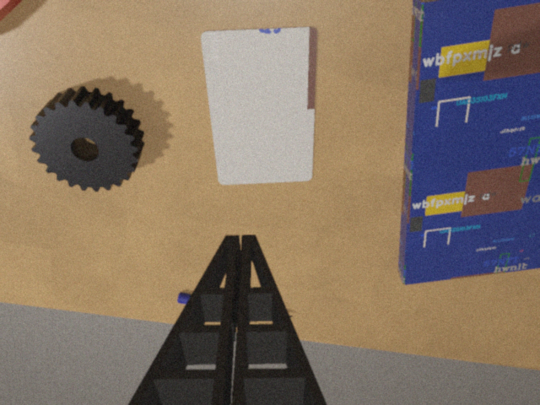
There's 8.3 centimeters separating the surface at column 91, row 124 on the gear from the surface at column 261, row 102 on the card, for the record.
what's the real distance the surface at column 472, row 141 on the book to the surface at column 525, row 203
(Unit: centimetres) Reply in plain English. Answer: Straight-line distance, the surface at column 472, row 141 on the book to the surface at column 525, row 203: 6 centimeters.
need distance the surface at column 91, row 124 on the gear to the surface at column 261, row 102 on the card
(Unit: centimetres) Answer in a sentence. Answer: A straight line from the surface at column 91, row 124 on the gear to the surface at column 261, row 102 on the card would be 8.3 centimeters long.
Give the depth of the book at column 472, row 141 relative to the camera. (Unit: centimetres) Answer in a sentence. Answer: The distance between the lens and the book at column 472, row 141 is 22.5 centimeters.
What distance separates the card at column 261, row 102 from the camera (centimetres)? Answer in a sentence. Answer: The range from the camera to the card at column 261, row 102 is 22 centimeters.
